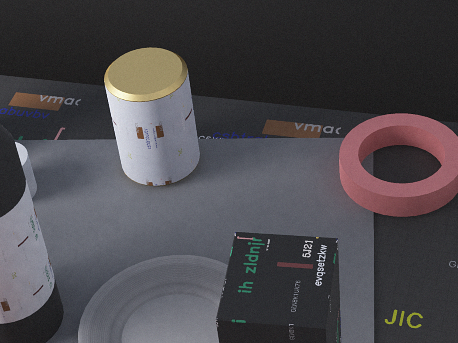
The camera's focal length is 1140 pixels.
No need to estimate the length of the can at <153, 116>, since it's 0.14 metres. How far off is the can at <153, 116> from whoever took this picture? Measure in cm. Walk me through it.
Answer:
Actual span ≈ 14.0 cm (given)
Endpoints: (140, 49), (167, 184)
Apparent span = √((167 − 140)² + (184 − 49)²) = 138 px
Depth = focal length × actual span / apparent span = 1140 × 14.0 / 138 = 115.7 cm
